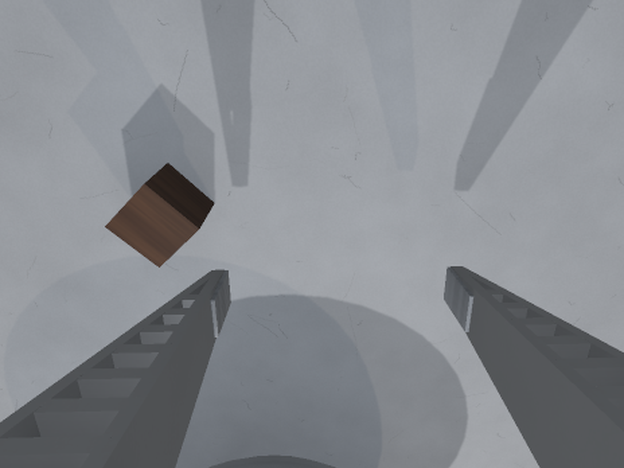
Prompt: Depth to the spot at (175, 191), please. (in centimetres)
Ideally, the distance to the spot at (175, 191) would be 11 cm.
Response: 14.6 cm

